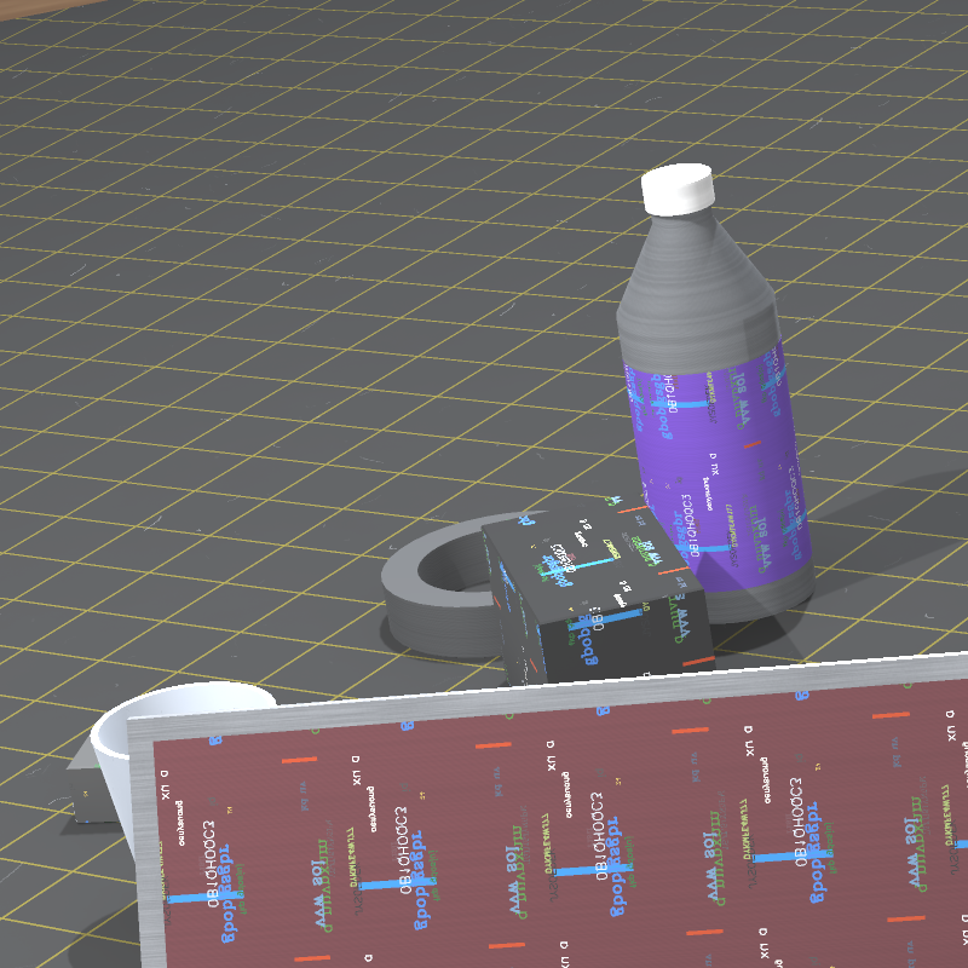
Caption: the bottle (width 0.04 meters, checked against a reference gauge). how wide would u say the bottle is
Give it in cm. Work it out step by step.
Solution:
True size ≈ 4.0 cm (your figure)
So the width is 4.0 cm.
